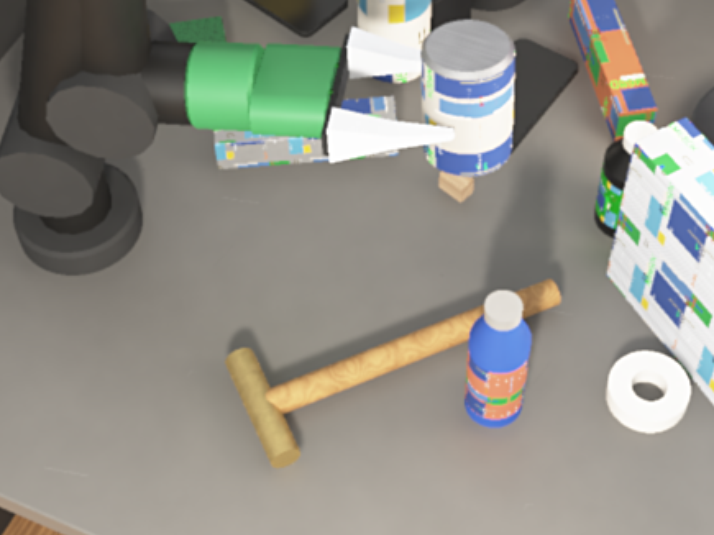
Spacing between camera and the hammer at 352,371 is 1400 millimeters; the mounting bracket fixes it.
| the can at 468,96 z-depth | 1240 millimeters. |
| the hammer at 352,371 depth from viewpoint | 1400 millimeters. |
